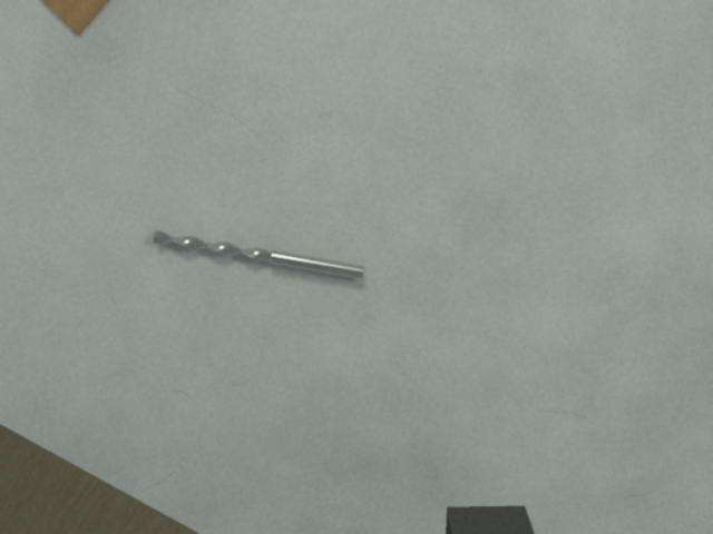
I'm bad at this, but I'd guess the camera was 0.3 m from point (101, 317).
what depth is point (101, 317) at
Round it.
0.19 m
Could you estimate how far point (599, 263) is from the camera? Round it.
0.18 m
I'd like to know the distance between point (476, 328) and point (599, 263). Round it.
0.04 m
